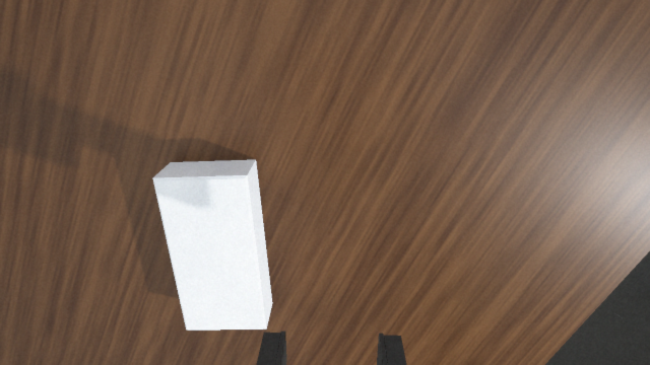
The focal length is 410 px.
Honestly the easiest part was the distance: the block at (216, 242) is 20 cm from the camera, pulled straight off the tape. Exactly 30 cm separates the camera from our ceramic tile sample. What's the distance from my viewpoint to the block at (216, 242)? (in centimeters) 20 cm
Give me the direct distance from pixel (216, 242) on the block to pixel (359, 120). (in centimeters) 9.1 cm
